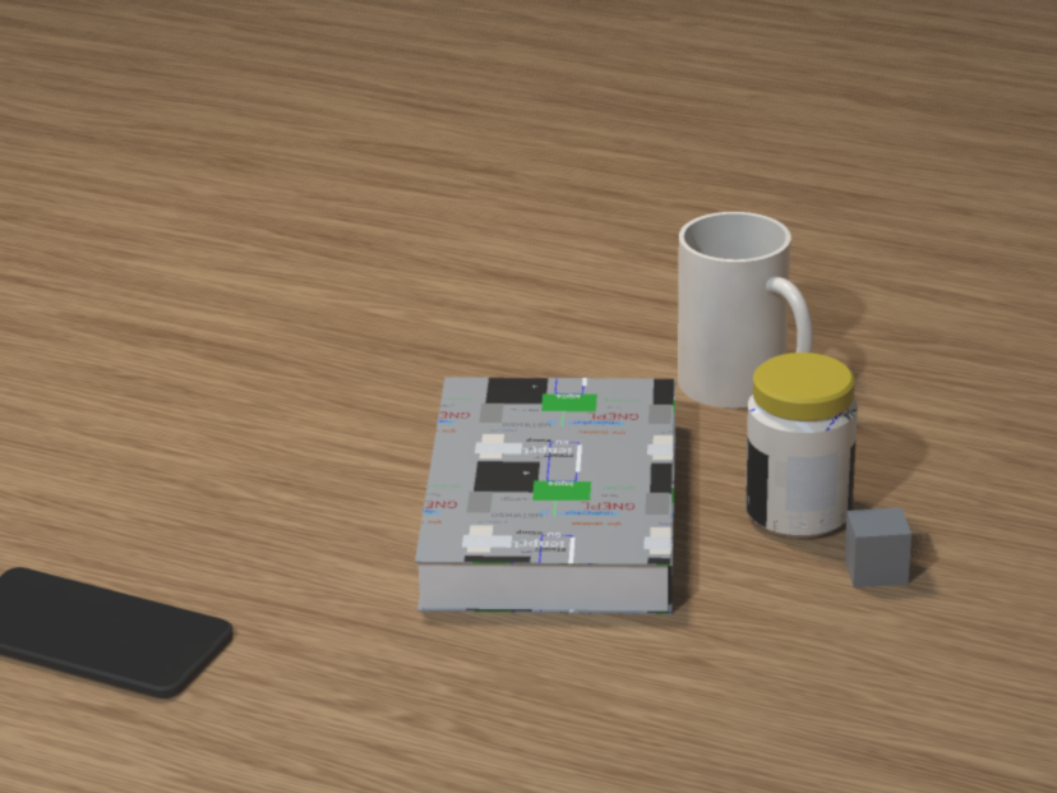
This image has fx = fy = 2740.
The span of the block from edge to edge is 0.04 m.
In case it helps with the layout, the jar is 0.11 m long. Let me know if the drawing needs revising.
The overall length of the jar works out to 0.11 m.
